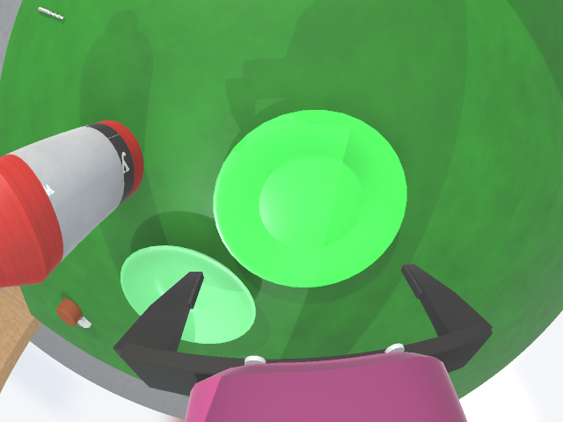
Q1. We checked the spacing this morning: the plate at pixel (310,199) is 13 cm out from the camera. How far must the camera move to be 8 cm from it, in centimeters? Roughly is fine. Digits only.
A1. 5

